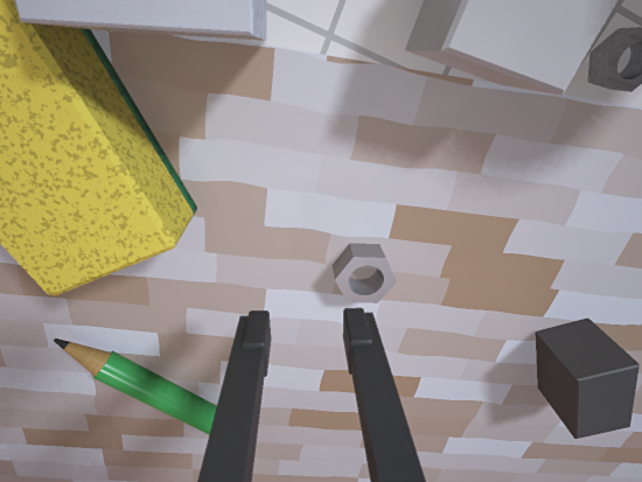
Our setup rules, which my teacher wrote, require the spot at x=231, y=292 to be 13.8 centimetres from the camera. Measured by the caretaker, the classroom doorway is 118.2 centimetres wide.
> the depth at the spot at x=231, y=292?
roughly 18.5 centimetres
